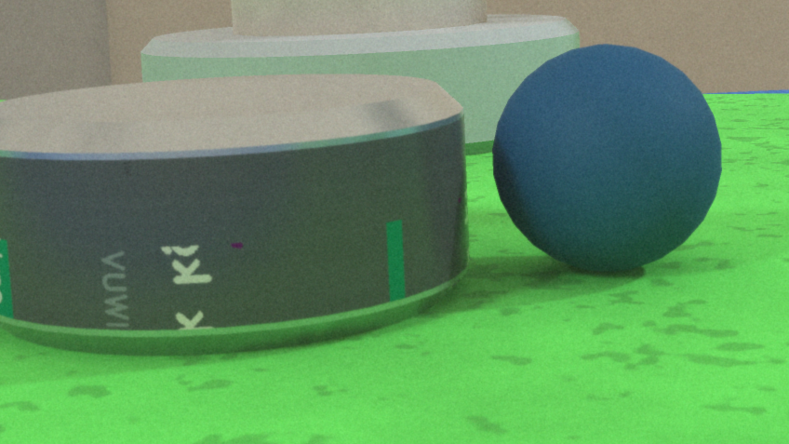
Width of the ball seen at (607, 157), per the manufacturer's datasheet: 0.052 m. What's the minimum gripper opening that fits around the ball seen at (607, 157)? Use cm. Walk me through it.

Physical size ~ 5.2 cm, as given
So the width is 5.2 cm.
